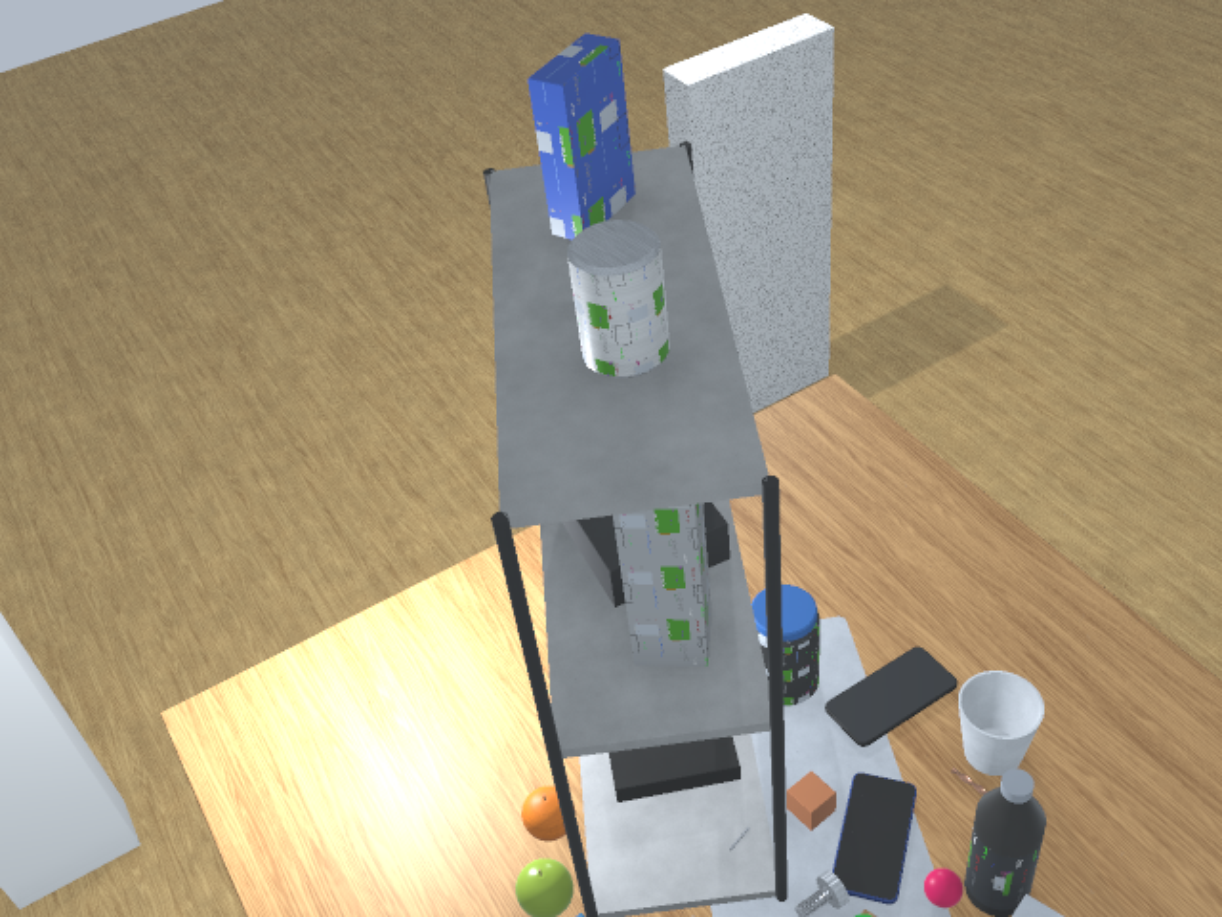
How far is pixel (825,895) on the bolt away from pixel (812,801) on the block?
0.1 meters.
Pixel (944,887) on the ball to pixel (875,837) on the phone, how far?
0.1 meters.
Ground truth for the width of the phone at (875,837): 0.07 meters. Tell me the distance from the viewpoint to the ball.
1.32 meters.
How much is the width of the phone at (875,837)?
0.07 meters.
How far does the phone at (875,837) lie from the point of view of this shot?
1.4 meters.
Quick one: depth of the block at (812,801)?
1.41 meters.
